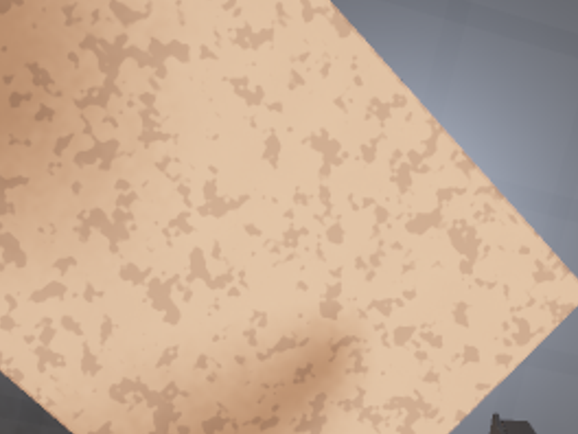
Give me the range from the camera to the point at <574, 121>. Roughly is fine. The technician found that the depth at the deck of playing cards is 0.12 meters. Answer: I'd say 0.16 meters.
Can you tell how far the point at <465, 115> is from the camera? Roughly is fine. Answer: Somewhere near 0.16 meters.
